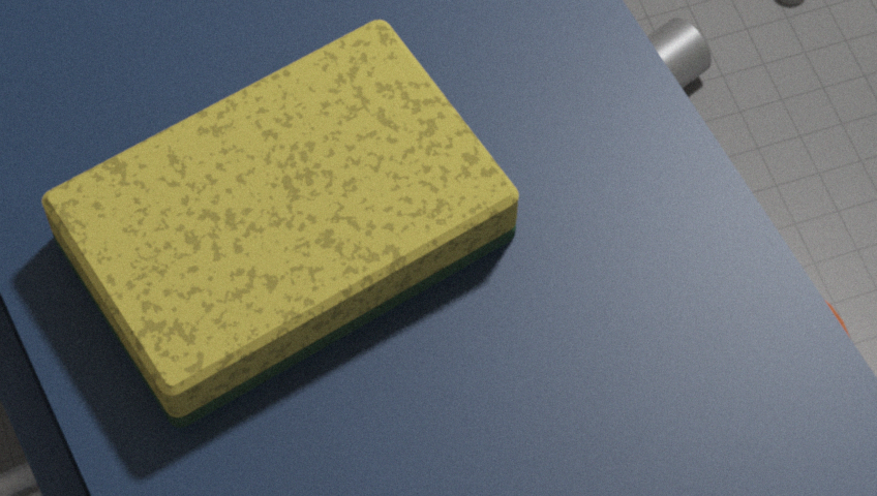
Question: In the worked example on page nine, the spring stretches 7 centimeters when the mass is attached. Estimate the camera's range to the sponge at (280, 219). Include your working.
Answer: Physical size ≈ 7.7 cm
Edges: (220, 101), (352, 331)
Apparent size = √((352 − 220)² + (331 − 101)²) = 265 px
Focal length ≈ 1960 px
Distance = focal length × physical size / apparent size = 1960 × 7.7 / 265 = 57.0 cm
